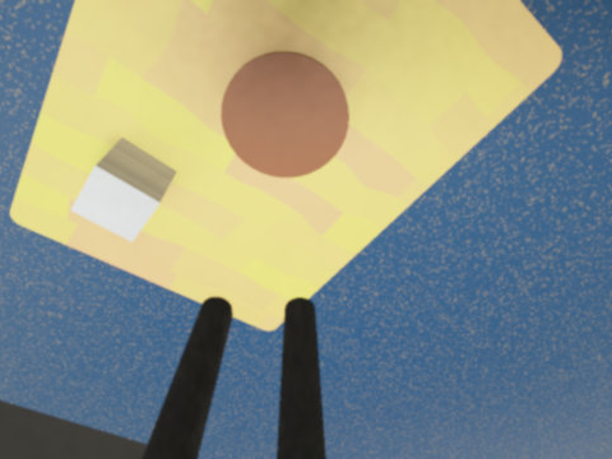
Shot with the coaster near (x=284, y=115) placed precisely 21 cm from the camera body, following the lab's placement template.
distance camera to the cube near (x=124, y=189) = 19.9 cm
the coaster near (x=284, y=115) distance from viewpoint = 21 cm
